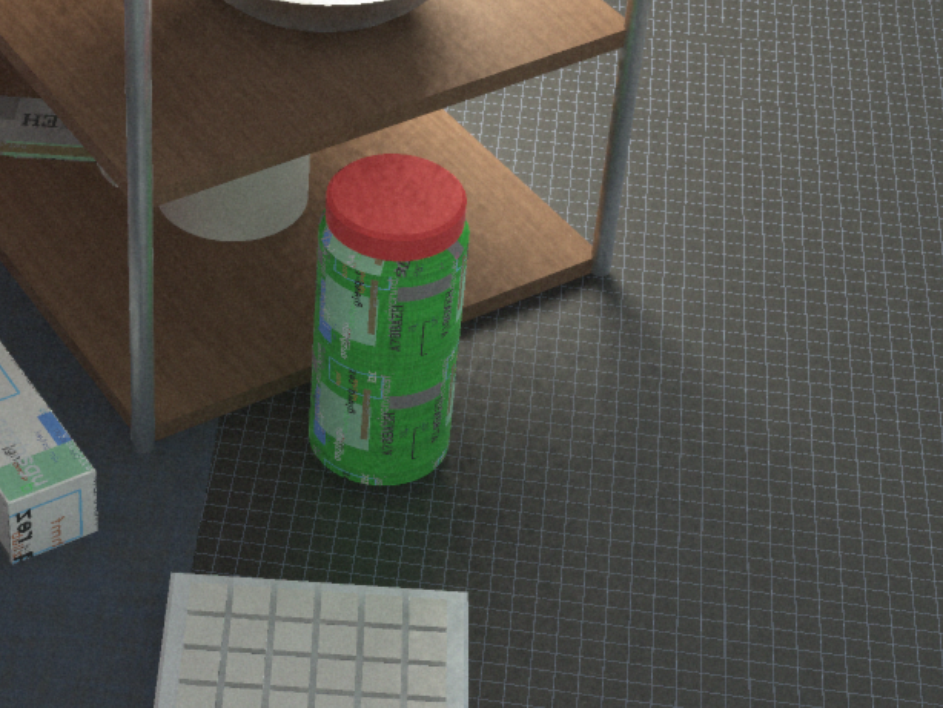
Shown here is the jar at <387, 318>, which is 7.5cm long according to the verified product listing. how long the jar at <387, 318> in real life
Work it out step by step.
Actual size ≈ 7.5 cm (your figure)
No estimate is needed, so the answer is 7.5 cm.
